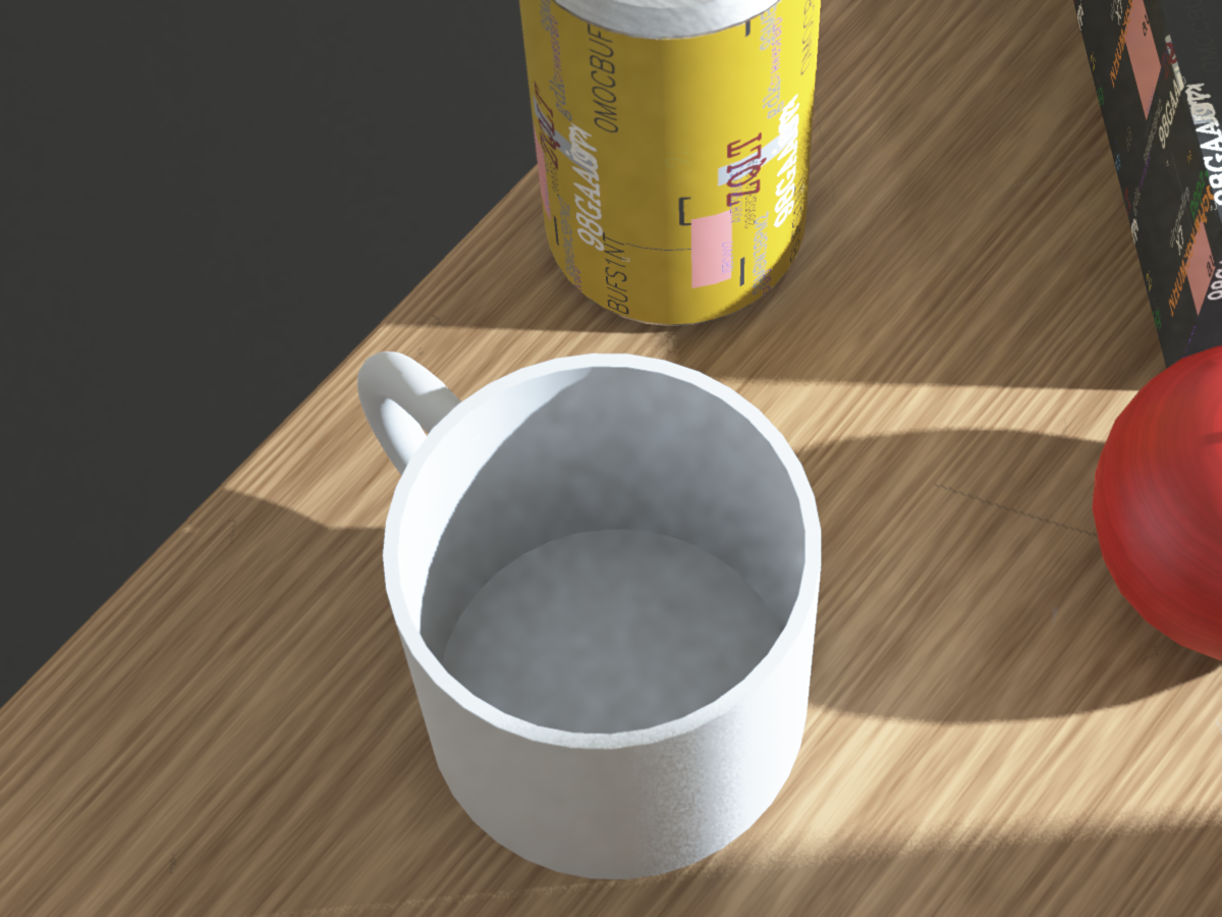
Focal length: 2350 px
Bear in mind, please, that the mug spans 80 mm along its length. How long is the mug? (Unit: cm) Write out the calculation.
Actual span = 8.0 cm (as stated)
So the length is 8.0 cm.
